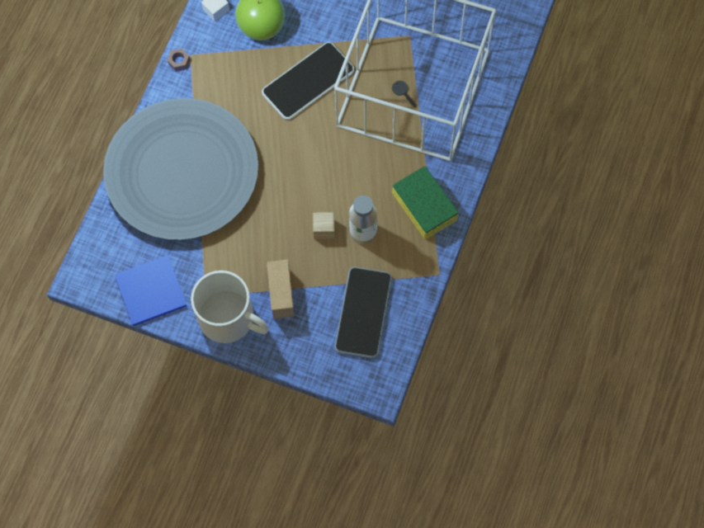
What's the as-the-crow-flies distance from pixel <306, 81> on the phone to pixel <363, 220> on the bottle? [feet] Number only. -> 1
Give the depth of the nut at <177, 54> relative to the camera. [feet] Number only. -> 7.6
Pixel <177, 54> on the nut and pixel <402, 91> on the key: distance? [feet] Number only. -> 1.3
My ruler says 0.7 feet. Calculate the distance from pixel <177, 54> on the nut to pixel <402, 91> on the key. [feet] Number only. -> 0.7
